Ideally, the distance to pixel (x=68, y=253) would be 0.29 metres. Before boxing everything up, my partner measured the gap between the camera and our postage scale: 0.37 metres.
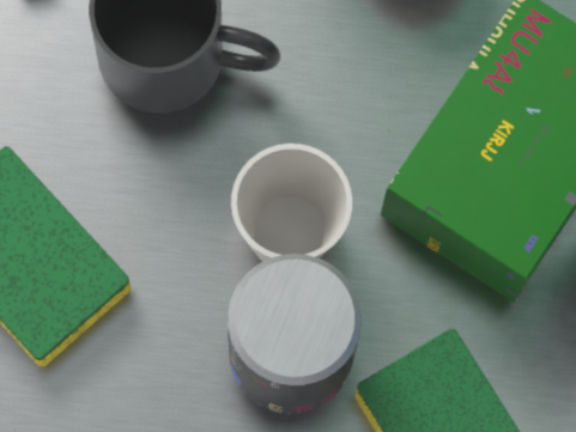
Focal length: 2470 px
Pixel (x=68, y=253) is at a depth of 1.45 metres.
